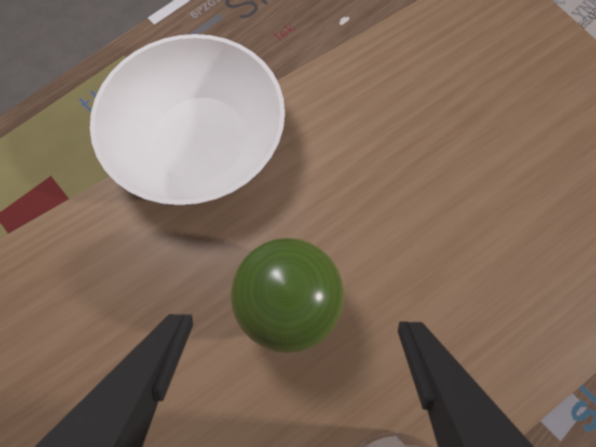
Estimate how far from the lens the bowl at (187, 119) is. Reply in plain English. 11.3 inches from the camera.
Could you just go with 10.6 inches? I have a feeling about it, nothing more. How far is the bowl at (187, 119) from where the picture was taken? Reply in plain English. It's about 11.3 inches away.
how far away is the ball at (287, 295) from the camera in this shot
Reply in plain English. That's 7.4 inches.
